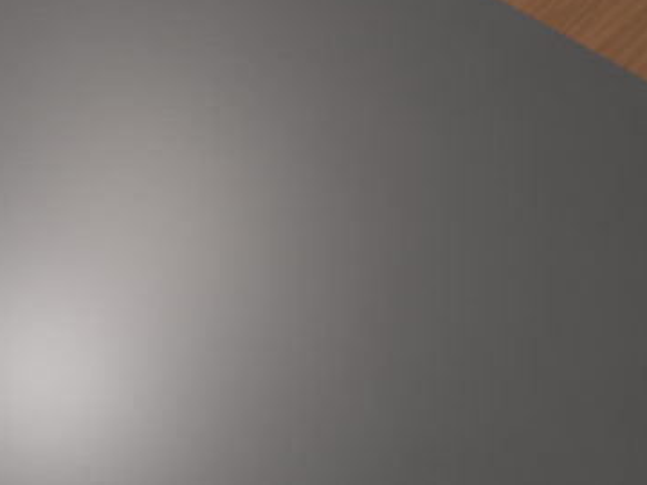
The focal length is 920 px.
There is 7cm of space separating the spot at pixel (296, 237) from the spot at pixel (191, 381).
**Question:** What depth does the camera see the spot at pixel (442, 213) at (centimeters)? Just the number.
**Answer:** 36.3

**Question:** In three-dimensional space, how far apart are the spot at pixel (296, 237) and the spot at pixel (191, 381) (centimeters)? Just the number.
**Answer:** 7

